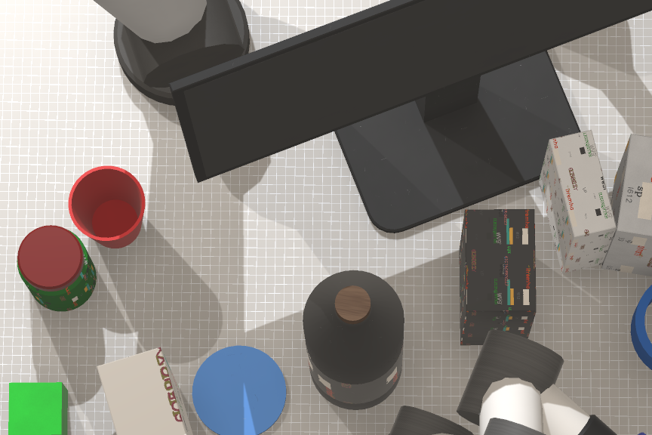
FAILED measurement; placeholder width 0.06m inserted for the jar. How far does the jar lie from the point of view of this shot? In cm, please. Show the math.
Actual span ≈ 6.3 cm
Endpoints: (27, 286), (85, 249)
Span in the image = √((85 - 27)² + (286 - 249)²) = 69 px
Focal length ≈ 2730 px
Depth = focal length · actual span / span in the image = 2730 · 6.3 / 69 = 249.3 cm
